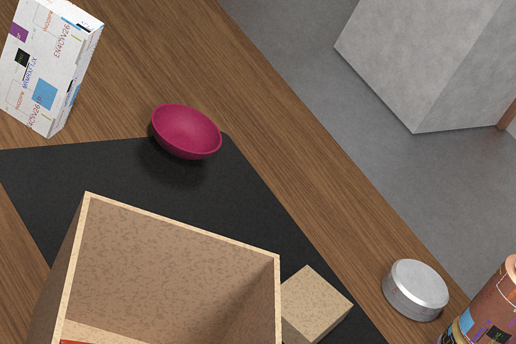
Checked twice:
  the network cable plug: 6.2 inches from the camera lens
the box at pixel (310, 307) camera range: 44.8 inches
